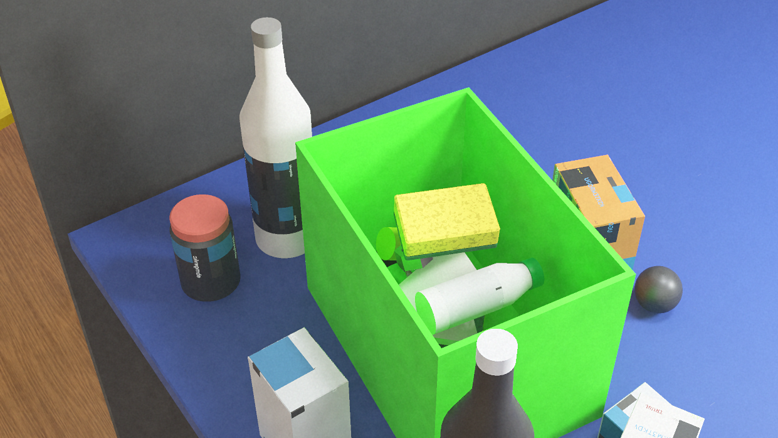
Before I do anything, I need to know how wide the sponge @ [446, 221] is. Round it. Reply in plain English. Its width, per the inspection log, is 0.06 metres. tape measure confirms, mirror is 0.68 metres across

0.06 metres

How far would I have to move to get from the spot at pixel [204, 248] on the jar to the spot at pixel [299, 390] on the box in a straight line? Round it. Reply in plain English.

It comes to 0.22 metres.

